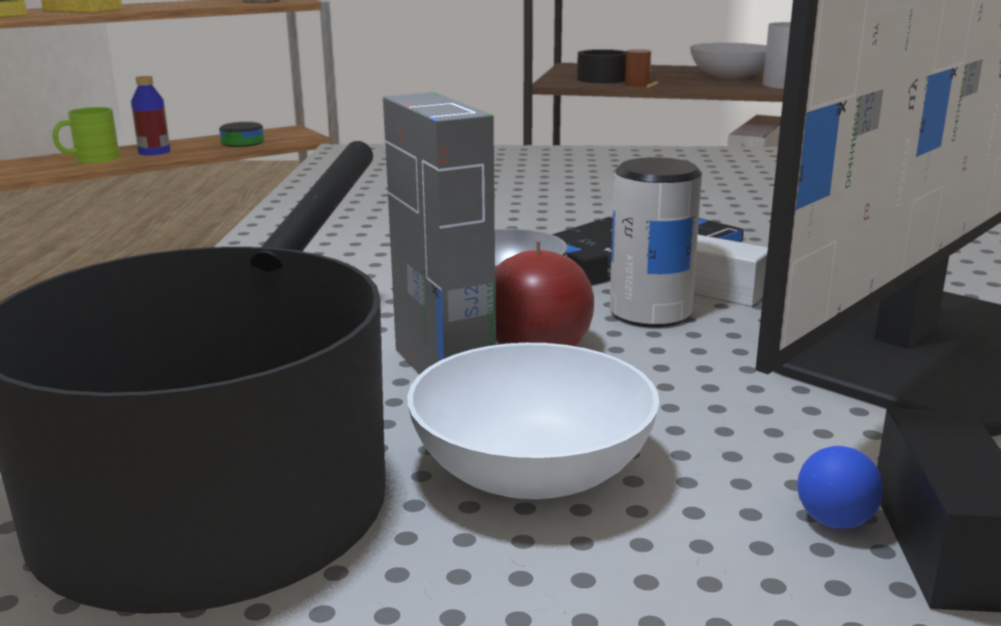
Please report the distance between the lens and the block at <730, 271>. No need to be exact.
about 32 in
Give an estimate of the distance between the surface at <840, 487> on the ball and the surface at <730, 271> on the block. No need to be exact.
about 13 in
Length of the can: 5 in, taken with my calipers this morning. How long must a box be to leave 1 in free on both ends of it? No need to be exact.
7 in
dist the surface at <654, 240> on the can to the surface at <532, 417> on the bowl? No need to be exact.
about 8 in
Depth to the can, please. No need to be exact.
about 28 in
